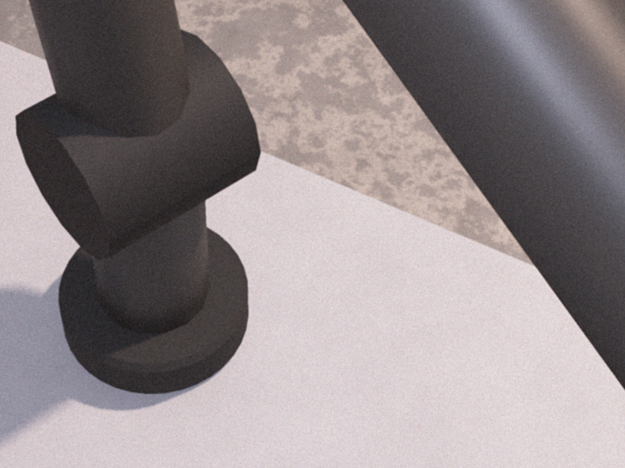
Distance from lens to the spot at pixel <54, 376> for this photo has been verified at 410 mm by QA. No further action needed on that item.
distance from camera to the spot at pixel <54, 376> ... 410 mm
